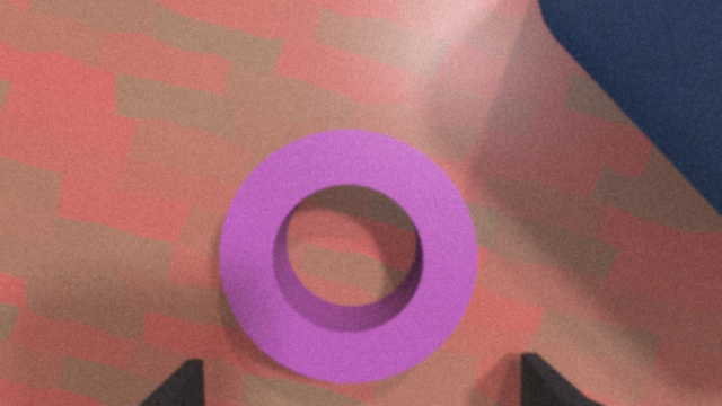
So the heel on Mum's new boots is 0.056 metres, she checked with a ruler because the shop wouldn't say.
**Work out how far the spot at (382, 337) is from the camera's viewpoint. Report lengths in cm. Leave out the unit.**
11.2

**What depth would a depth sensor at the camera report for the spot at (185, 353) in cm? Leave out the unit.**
13.3

